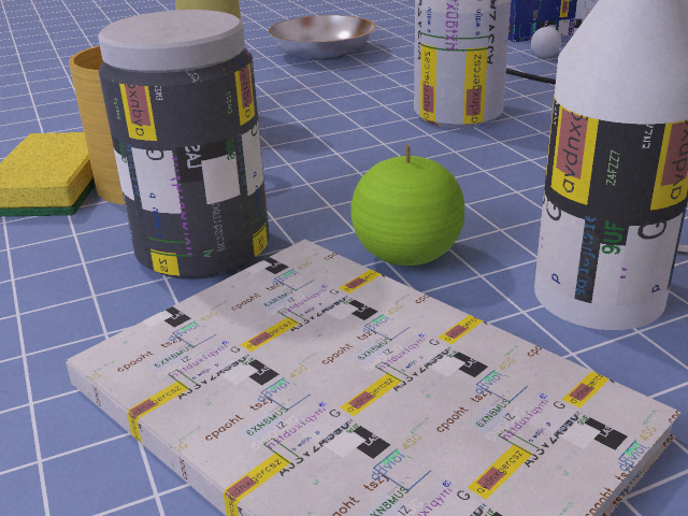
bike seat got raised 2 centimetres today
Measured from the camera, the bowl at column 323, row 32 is 90 centimetres away.
